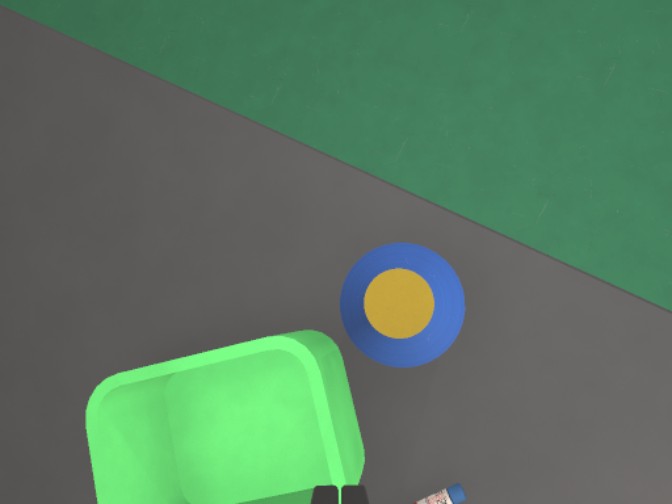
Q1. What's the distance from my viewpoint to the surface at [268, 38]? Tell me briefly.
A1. The surface at [268, 38] is at a depth of 126.2 cm.

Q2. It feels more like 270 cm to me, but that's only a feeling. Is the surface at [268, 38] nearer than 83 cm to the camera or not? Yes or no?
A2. No

